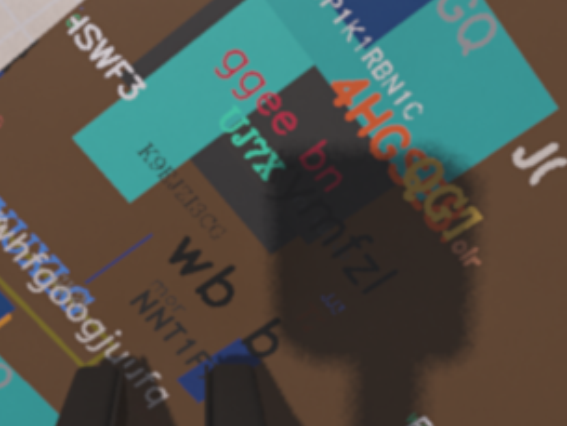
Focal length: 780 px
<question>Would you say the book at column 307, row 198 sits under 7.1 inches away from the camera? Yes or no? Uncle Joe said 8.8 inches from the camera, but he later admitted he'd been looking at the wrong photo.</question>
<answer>yes</answer>
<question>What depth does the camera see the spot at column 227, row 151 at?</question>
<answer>around 6 inches</answer>
